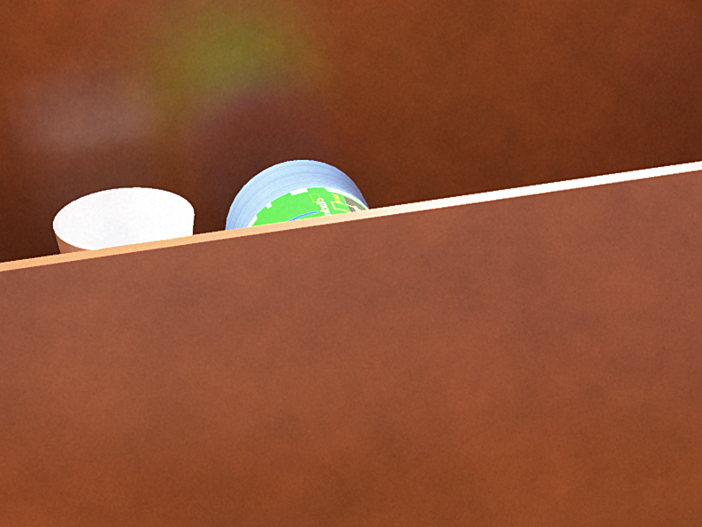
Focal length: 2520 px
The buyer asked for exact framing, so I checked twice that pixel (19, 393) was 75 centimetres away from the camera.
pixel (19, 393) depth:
75 centimetres
